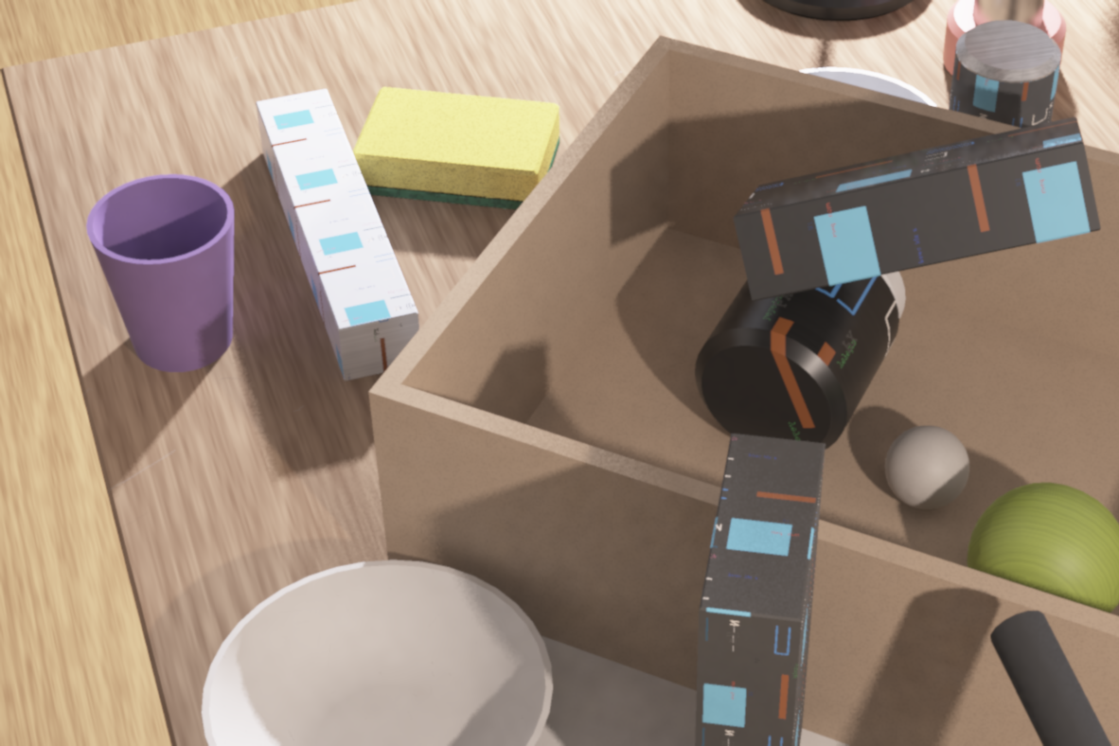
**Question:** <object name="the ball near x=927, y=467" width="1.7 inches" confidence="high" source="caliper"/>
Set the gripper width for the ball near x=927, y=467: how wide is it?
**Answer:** 1.7 inches

